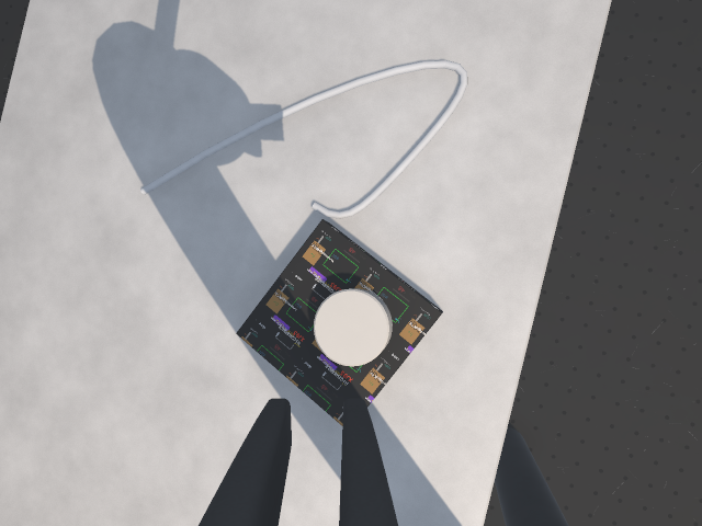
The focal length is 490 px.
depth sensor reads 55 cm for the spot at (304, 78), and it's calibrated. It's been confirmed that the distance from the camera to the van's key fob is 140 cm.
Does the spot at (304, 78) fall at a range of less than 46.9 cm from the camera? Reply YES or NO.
NO.
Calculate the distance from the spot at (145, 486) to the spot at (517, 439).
~103.6 cm.
